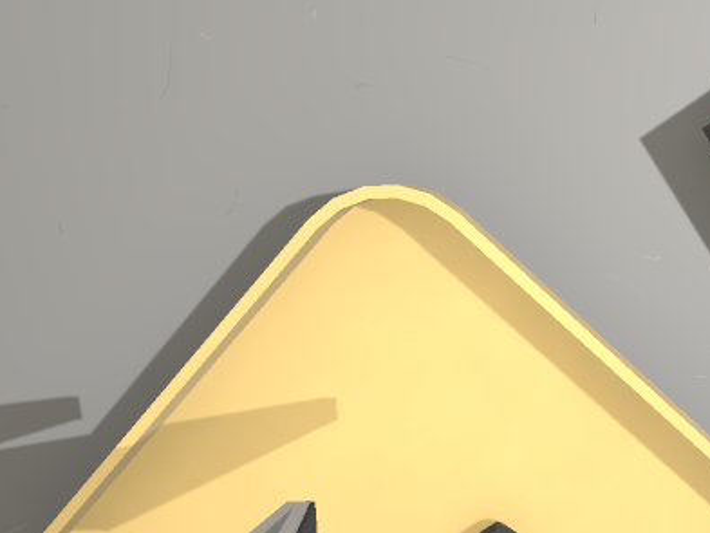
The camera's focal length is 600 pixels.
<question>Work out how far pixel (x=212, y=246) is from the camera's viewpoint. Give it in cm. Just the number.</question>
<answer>19.8</answer>
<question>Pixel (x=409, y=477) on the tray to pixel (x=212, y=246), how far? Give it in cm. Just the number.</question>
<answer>9.5</answer>
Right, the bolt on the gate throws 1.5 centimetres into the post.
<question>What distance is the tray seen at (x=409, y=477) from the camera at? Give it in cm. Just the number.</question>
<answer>19.2</answer>
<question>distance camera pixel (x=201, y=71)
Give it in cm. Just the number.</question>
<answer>19.1</answer>
